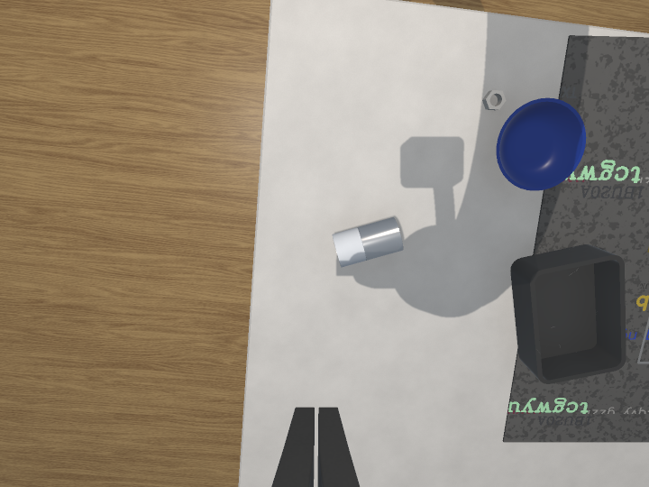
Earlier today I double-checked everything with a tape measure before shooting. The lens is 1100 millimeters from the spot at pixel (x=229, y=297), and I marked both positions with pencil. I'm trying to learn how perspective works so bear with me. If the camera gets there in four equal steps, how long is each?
275 millimeters
